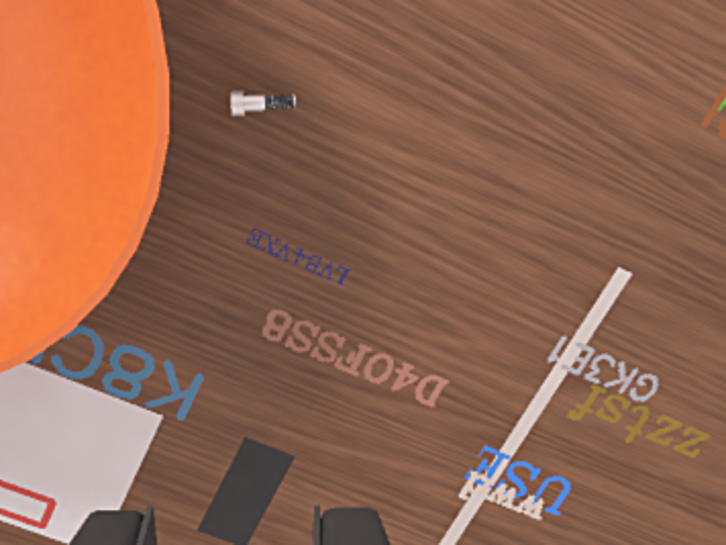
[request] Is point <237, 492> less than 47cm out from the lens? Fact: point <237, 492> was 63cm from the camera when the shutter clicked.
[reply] No
